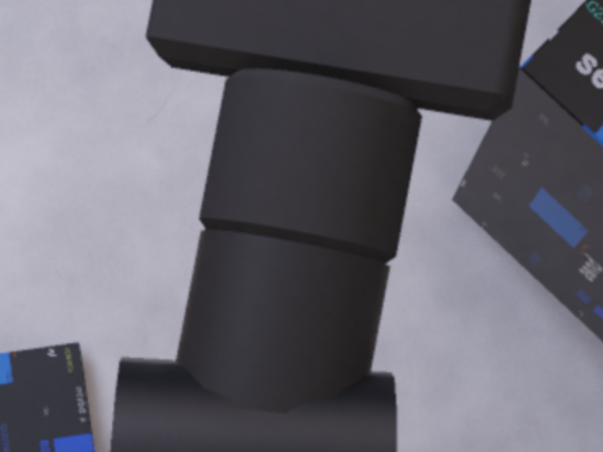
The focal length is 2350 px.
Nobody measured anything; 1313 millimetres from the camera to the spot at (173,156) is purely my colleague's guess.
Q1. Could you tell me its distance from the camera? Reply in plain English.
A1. The spot at (173,156) is at a depth of 970 millimetres.

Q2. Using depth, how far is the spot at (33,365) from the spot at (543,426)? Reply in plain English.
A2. The direct distance between the spot at (33,365) and the spot at (543,426) works out to 207 millimetres.

